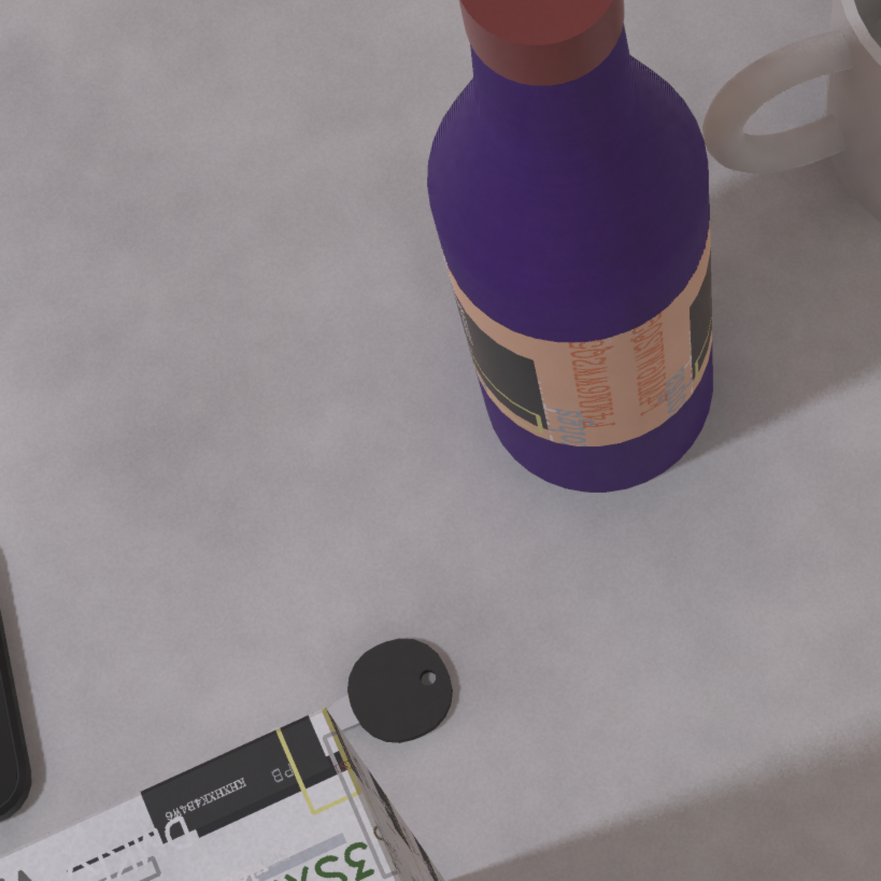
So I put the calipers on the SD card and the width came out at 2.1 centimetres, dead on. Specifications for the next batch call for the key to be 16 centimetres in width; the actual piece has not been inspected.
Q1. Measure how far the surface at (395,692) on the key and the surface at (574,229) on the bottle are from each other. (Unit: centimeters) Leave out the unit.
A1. 17.7

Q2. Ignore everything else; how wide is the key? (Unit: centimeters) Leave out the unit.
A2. 2.6

